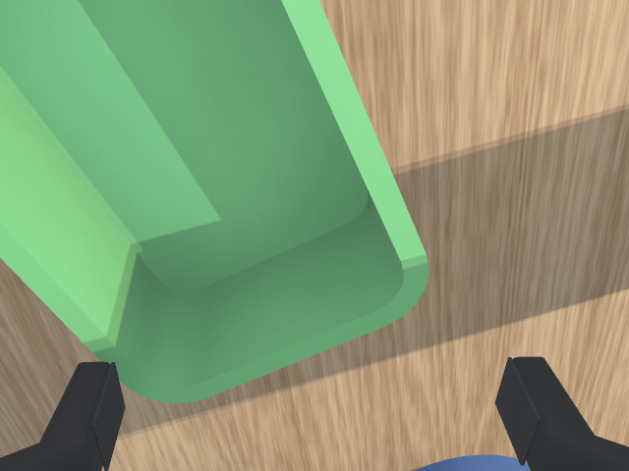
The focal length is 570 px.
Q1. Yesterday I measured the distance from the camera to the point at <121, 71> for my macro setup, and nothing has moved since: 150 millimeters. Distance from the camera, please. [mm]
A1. 150 millimeters.

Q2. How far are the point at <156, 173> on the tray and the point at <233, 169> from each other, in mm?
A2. 23 millimeters.

